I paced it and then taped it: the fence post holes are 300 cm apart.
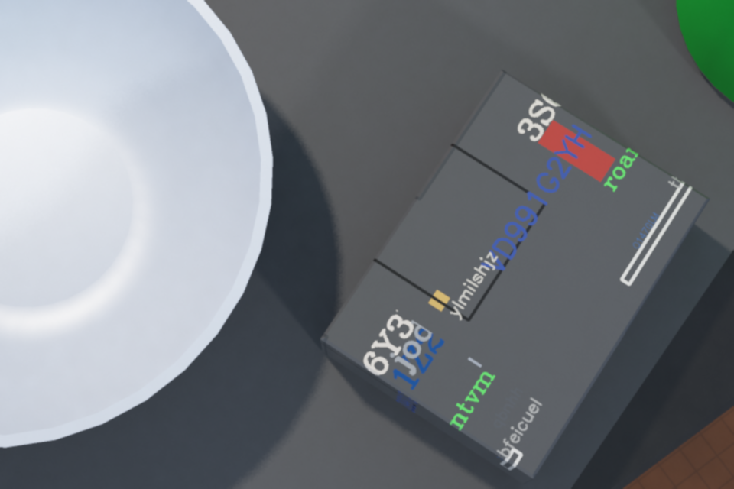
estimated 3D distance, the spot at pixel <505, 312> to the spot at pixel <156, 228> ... 10.1 cm
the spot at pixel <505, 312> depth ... 39.3 cm
